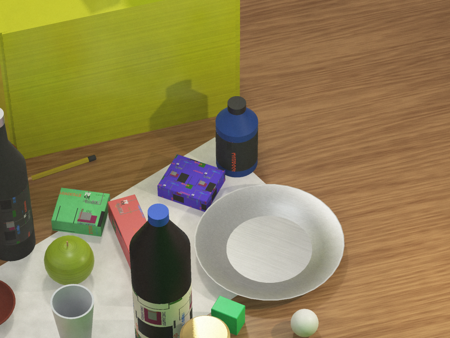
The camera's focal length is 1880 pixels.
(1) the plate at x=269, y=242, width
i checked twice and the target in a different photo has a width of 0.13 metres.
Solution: 0.24 metres
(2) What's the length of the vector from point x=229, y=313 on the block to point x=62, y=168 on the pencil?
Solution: 0.43 metres
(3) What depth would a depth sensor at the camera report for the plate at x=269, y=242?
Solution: 2.99 metres
